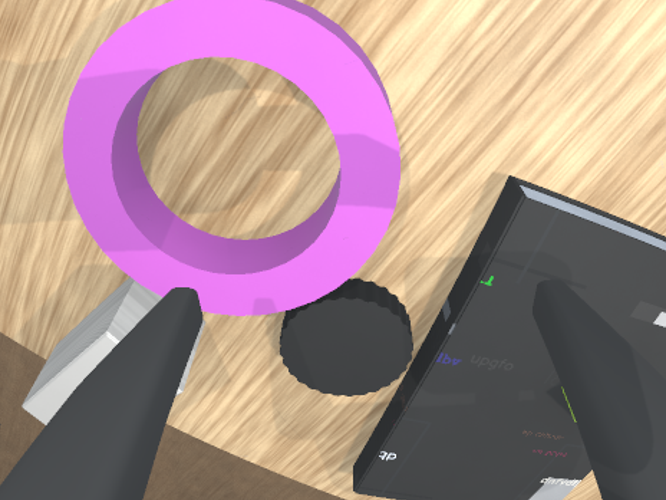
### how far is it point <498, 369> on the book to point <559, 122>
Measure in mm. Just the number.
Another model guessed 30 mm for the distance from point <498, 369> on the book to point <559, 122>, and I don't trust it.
105

